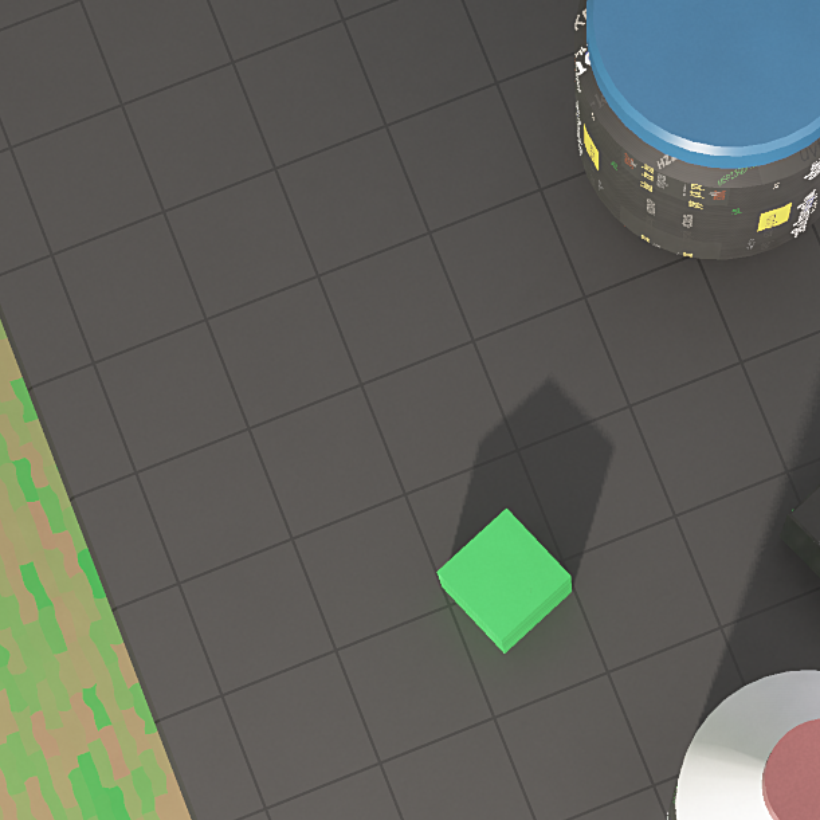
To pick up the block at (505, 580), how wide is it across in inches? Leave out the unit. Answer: 1.2
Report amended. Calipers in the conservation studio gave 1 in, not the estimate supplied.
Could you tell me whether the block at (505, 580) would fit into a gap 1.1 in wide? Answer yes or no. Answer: Yes.
